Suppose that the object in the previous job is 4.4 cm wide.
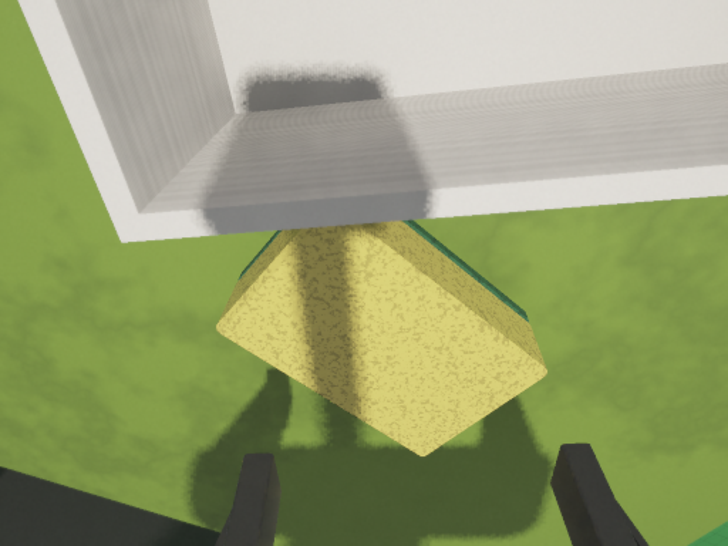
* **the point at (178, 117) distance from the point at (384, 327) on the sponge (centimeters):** 7.6
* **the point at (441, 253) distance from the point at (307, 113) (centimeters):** 5.8
